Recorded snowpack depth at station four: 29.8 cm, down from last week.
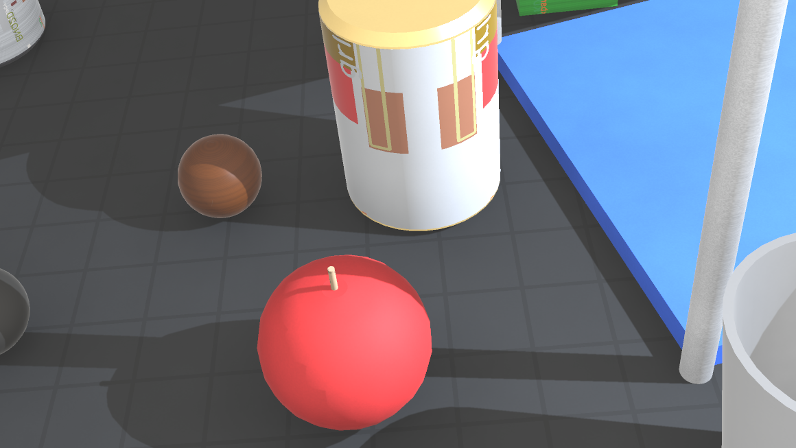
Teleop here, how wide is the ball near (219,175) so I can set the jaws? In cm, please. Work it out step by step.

Distance ~ 46.9 cm
Opposite edges: (190, 146), (248, 205)
Apparent size = sqrt((248 - 190)**2 + (205 - 146)**2) = 83 px
Focal length ~ 1010 px
True size = distance * apparent size / focal length = 46.9 * 83 / 1010 = 3.9 cm
